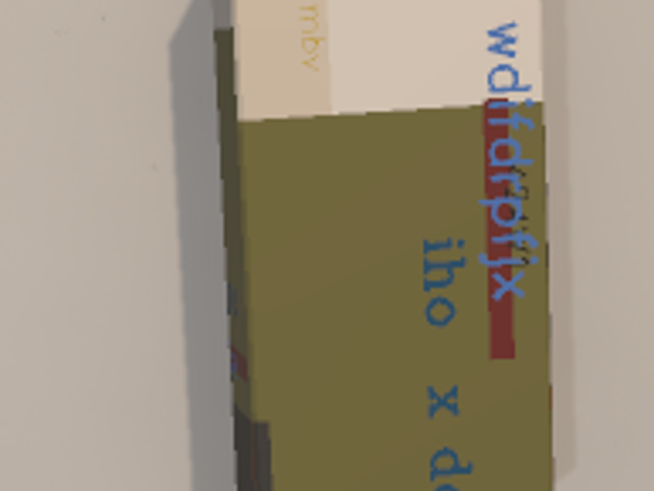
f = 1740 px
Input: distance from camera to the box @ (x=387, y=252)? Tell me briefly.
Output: About 13 in from the camera.
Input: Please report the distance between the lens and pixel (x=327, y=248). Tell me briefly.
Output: Depth: 12.9 in.
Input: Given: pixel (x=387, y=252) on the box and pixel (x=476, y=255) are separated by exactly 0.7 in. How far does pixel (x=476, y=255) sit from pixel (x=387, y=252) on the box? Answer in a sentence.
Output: It's 0.7 in, as stated.
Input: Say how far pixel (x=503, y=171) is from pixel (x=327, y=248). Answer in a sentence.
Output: I get 1.5 in.
